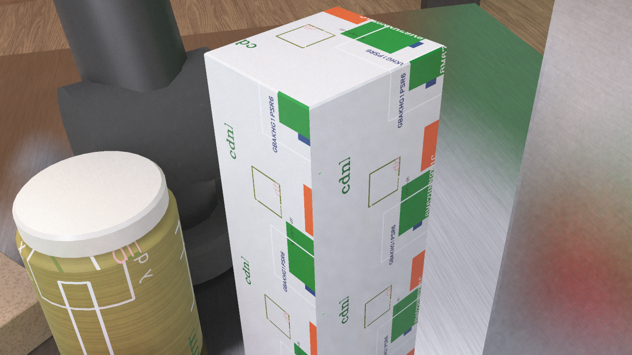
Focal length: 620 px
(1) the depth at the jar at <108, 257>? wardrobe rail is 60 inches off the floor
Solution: Around 12.3 inches
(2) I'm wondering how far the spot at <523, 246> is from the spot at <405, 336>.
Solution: Around 6.6 inches
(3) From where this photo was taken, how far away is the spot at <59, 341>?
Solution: Around 13.9 inches
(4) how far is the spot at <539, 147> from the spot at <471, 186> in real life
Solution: Around 15 inches
